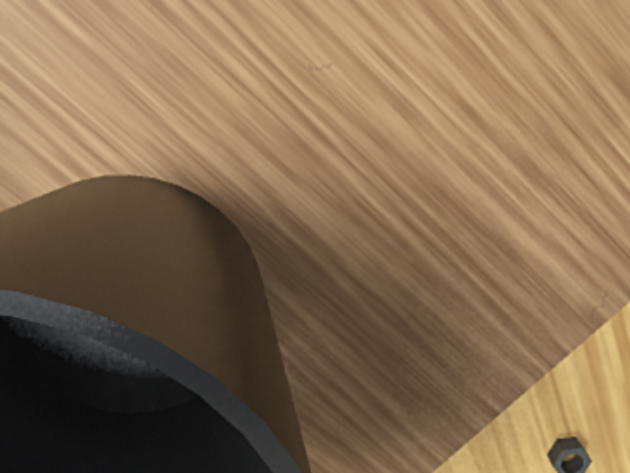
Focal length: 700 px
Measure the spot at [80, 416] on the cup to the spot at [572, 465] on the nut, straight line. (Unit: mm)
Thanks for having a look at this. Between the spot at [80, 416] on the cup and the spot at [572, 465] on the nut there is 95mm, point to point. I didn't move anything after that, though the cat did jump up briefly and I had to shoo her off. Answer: 95
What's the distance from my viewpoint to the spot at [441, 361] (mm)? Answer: 133
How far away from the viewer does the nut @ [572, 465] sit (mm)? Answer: 142
